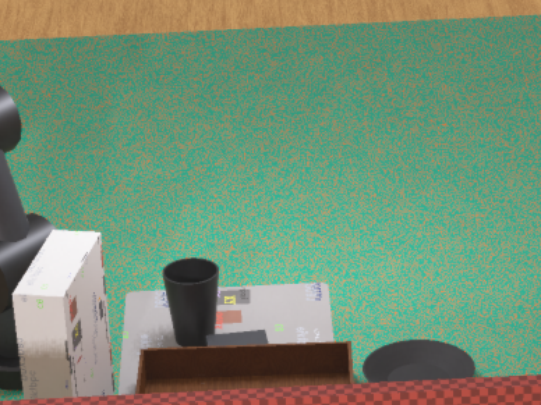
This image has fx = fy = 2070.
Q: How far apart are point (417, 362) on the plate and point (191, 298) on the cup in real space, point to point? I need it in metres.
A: Around 0.3 metres
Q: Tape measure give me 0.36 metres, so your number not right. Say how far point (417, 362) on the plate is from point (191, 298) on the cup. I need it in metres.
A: 0.36 metres
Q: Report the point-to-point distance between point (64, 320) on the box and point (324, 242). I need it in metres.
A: Around 0.79 metres
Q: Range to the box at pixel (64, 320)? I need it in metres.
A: Around 2.85 metres
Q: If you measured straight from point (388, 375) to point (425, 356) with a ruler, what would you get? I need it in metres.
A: Around 0.07 metres
